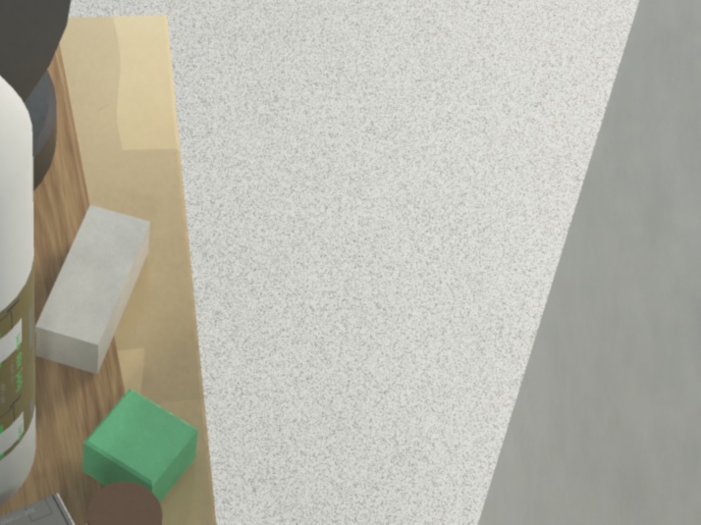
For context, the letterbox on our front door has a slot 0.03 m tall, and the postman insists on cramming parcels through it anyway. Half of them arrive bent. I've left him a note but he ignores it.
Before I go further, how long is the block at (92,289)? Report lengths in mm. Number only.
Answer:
87
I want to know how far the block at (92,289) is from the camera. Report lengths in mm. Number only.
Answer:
1024
